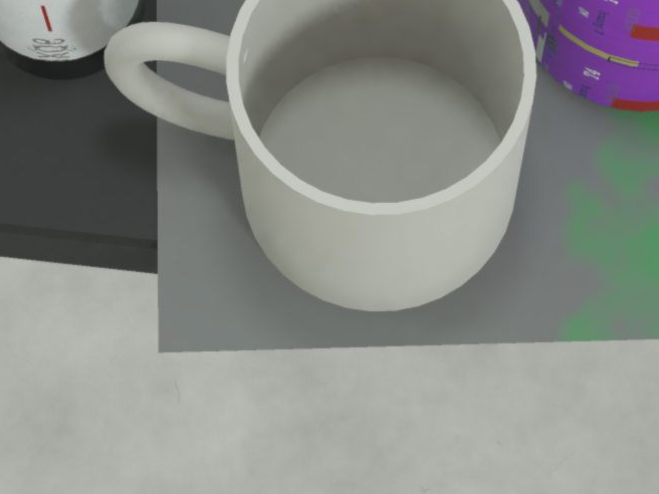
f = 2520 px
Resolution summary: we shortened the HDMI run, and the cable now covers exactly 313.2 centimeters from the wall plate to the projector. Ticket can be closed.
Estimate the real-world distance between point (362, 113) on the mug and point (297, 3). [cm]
6
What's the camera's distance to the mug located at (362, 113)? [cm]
71.4
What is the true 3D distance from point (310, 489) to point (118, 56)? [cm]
89.5
